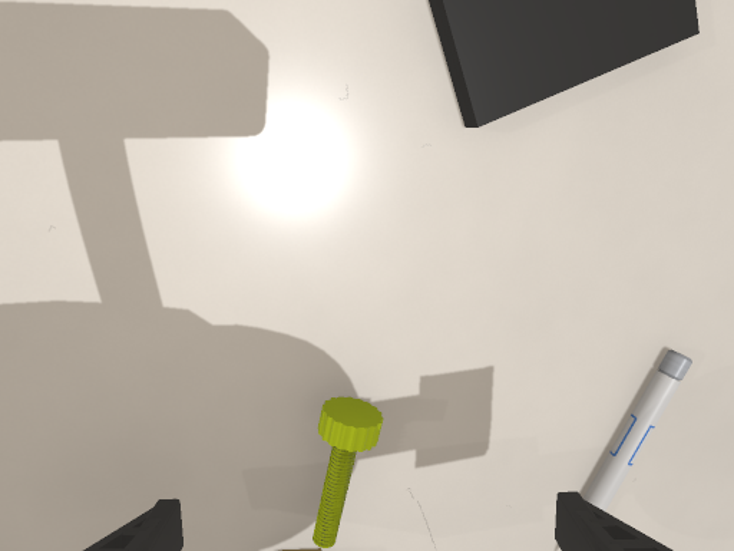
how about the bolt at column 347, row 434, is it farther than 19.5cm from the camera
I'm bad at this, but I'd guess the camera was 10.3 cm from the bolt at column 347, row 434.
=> No.
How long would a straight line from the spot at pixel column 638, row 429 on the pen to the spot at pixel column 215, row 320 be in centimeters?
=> That's roughly 16.1cm.
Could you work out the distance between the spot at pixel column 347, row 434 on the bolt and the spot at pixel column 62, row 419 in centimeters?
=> Roughly 8.1cm in a straight line.
